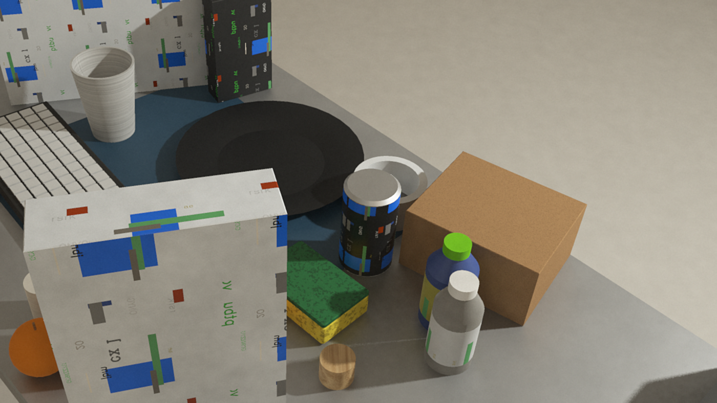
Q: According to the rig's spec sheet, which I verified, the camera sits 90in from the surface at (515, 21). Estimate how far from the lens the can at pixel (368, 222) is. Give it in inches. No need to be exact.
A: 26
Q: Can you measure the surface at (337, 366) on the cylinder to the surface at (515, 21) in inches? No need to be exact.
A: 73
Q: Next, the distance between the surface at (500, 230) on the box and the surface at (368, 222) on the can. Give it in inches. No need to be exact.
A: 4
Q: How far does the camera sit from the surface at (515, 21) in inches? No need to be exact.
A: 90
